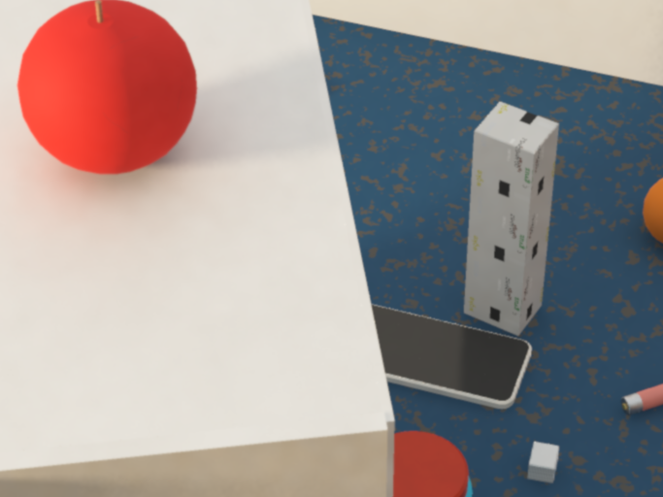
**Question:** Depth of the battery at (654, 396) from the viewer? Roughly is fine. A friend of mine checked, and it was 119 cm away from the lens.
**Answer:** That's given as 119 cm.

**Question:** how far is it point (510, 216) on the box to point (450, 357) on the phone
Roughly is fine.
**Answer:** 10 cm

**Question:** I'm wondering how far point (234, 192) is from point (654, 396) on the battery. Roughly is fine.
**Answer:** 54 cm

